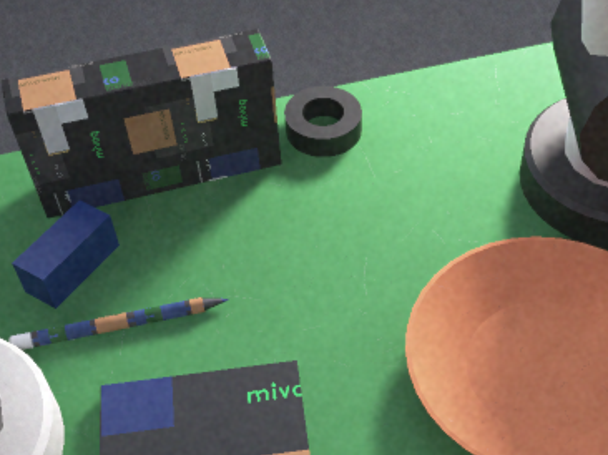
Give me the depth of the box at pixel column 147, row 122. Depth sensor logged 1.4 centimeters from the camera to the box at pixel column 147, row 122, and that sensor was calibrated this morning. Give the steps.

1.4 centimeters can't be right, so I'll go by the picture.
True size ≈ 10.3 cm
Opposite edges: (132, 53), (160, 192)
Apparent size = √((160 − 132)² + (192 − 53)²) = 142 px
Focal length ≈ 960 px
Distance = focal length × true size / apparent size = 960 × 10.3 / 142 = 69.6 cm
